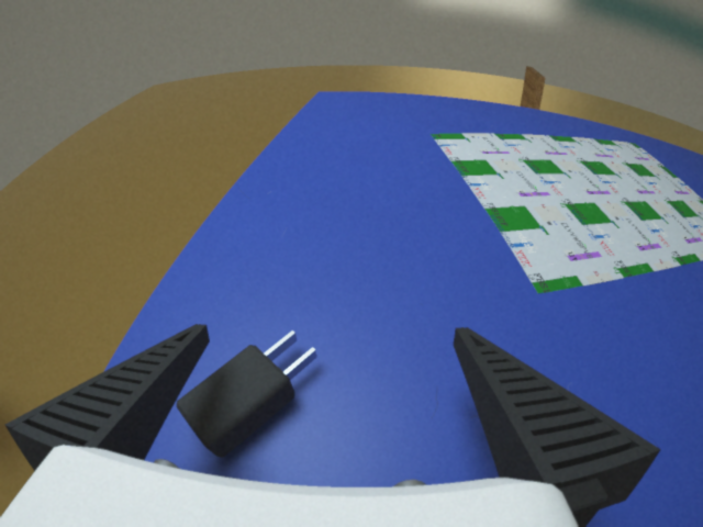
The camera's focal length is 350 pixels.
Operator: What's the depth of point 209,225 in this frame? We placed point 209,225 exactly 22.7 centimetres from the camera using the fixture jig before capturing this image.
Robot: 22.7 centimetres.
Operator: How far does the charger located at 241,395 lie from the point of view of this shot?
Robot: It's 12 centimetres away.
